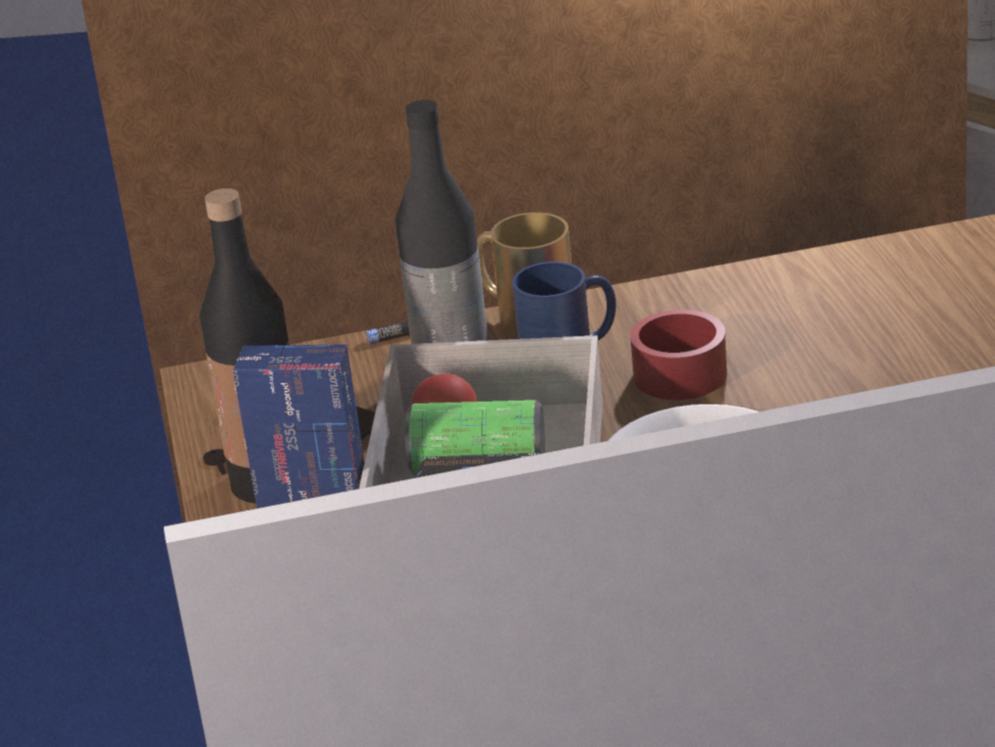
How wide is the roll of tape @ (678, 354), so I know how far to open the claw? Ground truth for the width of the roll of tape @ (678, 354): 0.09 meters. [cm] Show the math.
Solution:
True size: about 9.0 cm (from the question)
No estimate is needed, so the answer is 9.0 cm.
